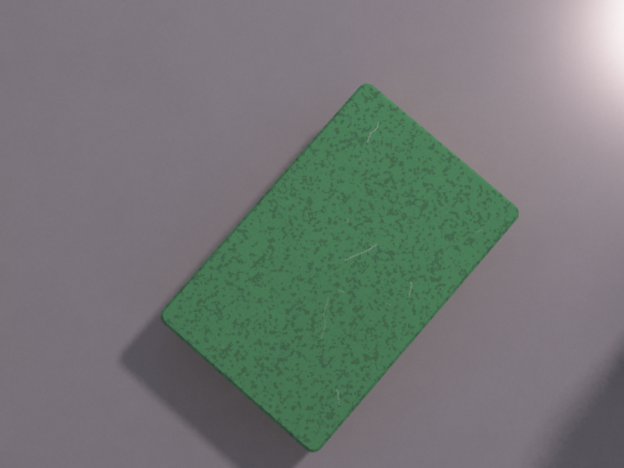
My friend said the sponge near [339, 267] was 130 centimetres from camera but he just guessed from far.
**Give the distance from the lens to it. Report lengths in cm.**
35.6 centimetres

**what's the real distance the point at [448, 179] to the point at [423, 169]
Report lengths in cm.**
0.9 centimetres

